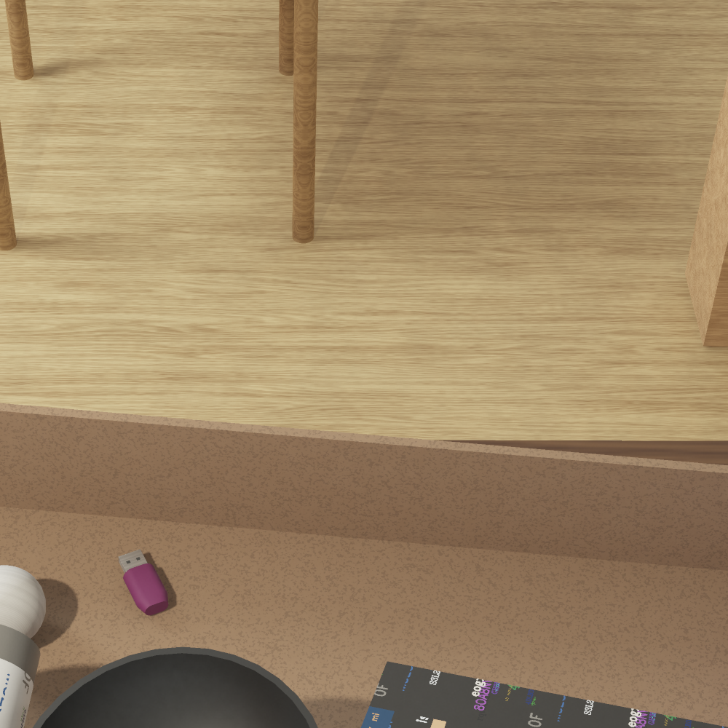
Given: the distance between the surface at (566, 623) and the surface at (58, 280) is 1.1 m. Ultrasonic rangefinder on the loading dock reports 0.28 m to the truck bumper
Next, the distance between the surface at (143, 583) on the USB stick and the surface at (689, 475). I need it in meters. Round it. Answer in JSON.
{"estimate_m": 0.22}

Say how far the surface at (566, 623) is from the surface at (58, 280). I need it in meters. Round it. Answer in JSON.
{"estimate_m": 1.1}

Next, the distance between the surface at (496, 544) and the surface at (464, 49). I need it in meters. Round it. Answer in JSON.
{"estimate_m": 1.39}

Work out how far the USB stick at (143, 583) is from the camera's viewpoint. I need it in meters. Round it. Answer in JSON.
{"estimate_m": 0.67}

